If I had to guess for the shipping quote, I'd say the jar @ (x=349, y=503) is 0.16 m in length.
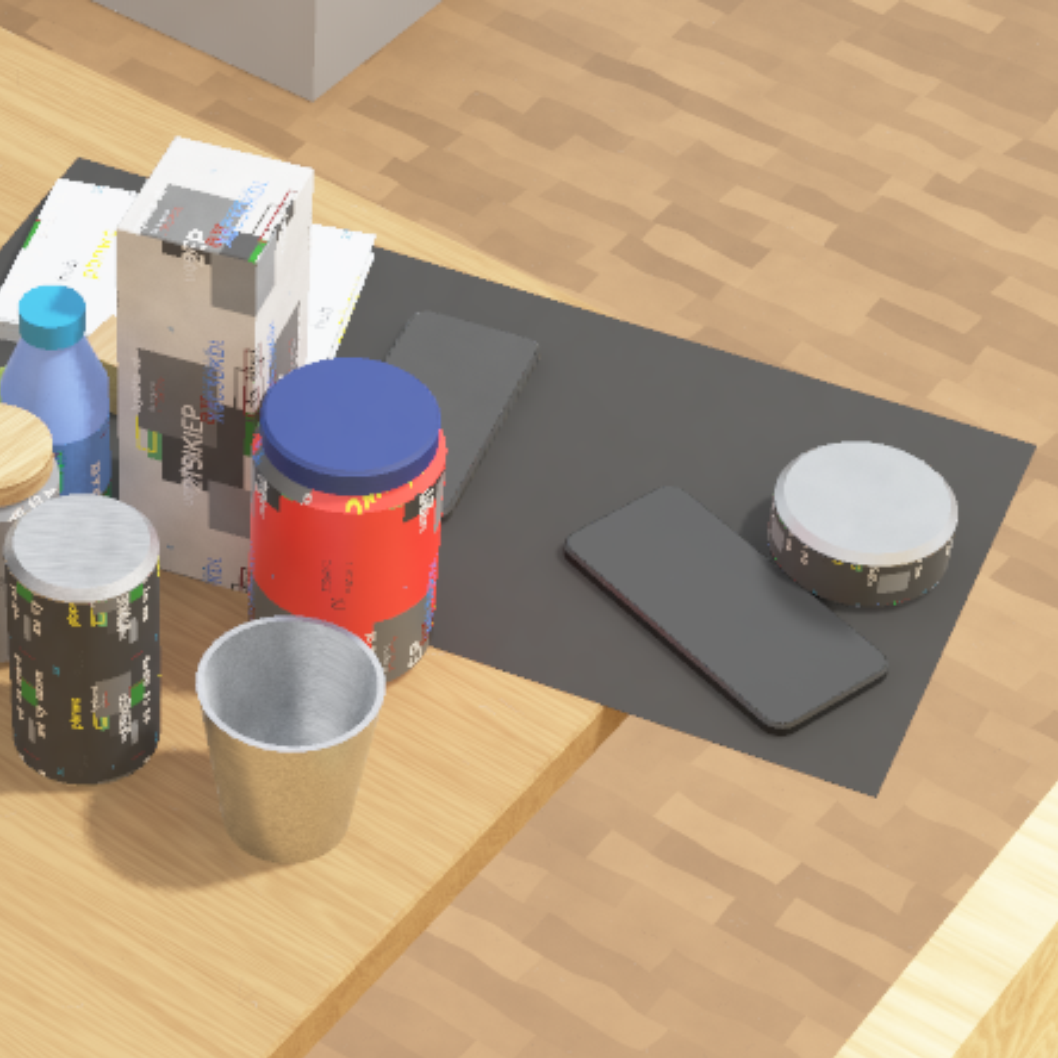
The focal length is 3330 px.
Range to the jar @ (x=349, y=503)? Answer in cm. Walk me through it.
Physical size ≈ 11.6 cm
Edges: (337, 622), (355, 358)
Size in pixels = √((355 − 337)² + (622 − 358)²) = 265 px
Depth = focal length × physical size / size in pixels = 3330 × 11.6 / 265 = 145.8 cm
